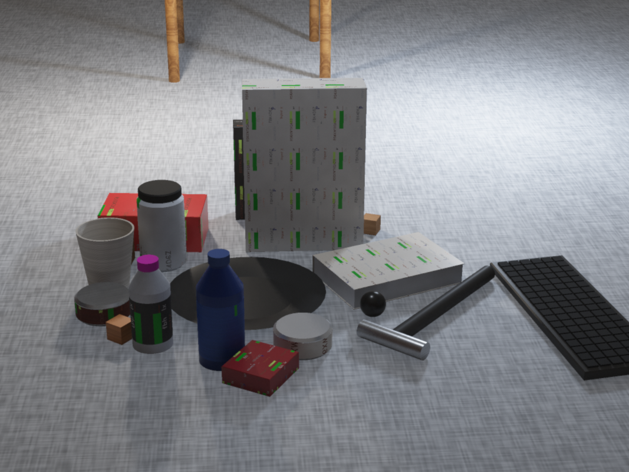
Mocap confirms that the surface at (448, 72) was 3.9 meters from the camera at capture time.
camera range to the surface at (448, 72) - 3.9 meters
